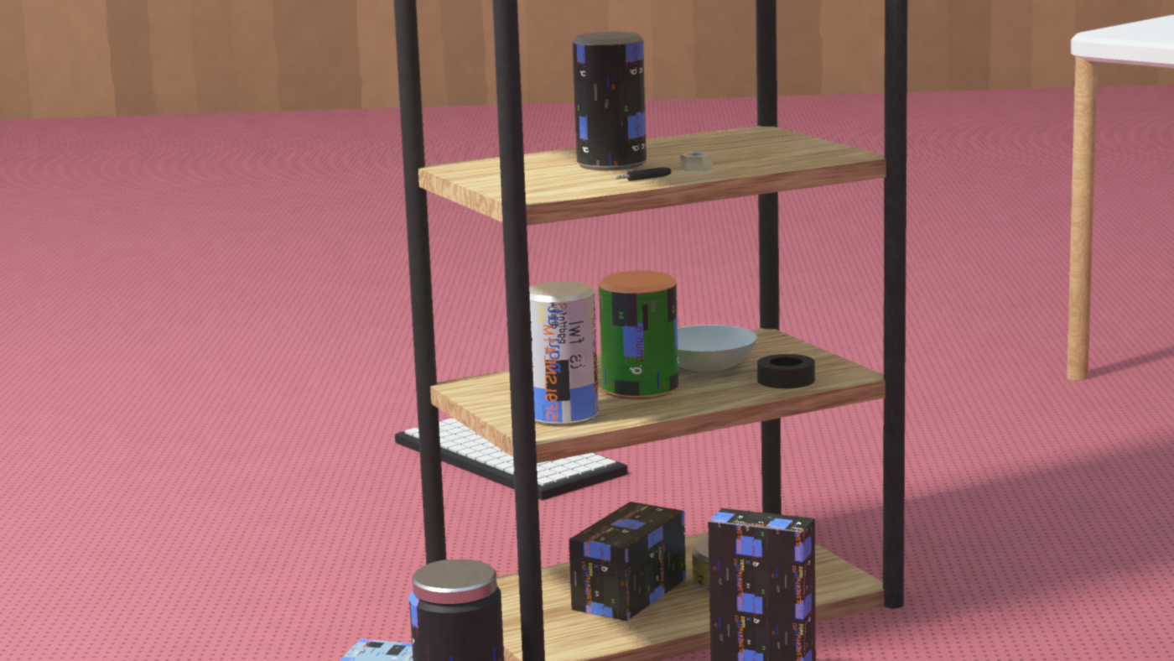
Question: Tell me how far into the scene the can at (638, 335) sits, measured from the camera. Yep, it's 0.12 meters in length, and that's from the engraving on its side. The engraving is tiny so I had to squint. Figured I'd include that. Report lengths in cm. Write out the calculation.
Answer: Physical size ≈ 12.0 cm (given)
Edge pixels: (637, 271), (640, 398)
Apparent size = √((640 - 637)² + (398 - 271)²) = 127 px
Focal length ≈ 2070 px
Distance from the camera = focal length · physical size / apparent size = 2070 · 12.0 / 127 = 195.6 cm
